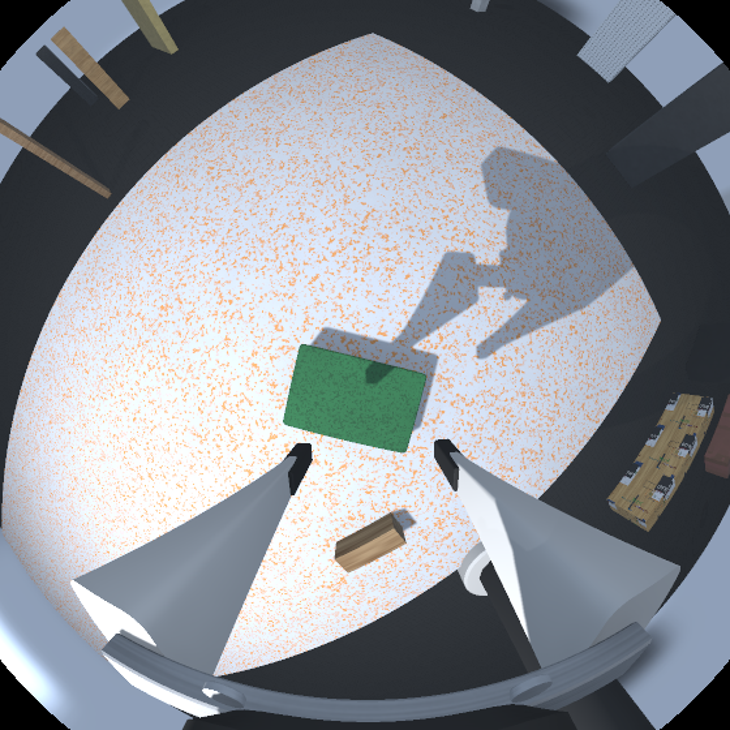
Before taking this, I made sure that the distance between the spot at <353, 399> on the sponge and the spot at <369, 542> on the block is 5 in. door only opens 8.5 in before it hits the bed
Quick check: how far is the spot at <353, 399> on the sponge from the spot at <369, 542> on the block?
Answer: 5 in
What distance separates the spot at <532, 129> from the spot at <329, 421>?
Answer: 63.6 in
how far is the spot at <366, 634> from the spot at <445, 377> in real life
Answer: 58.4 in
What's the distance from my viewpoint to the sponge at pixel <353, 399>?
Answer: 8 in
